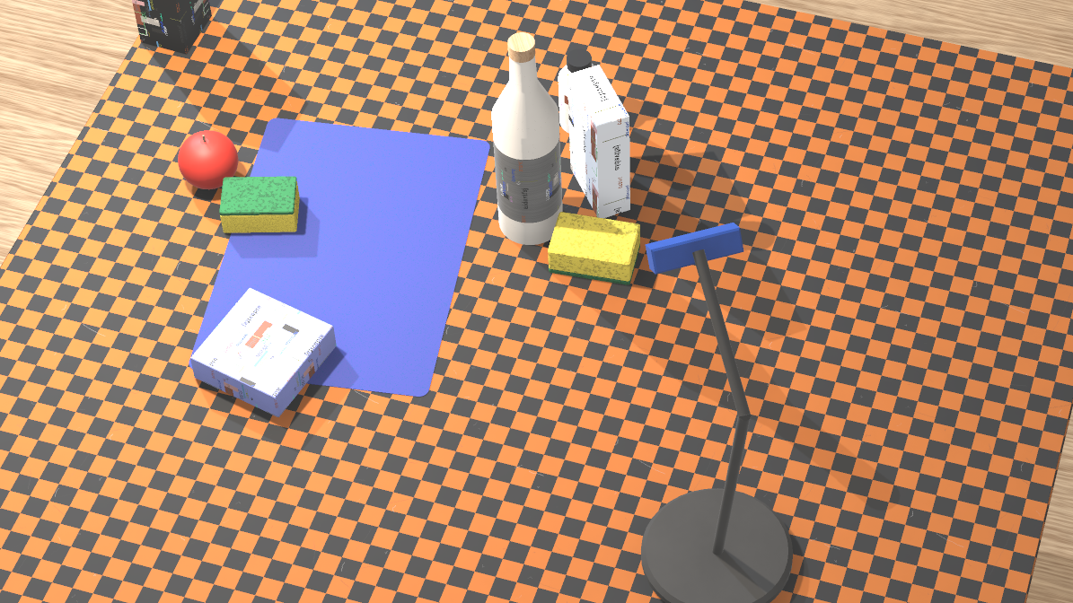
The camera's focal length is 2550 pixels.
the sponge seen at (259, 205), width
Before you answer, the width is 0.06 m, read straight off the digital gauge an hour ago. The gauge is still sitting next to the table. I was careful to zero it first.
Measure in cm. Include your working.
Physical span = 6.0 cm (given)
So the width is 6.0 cm.
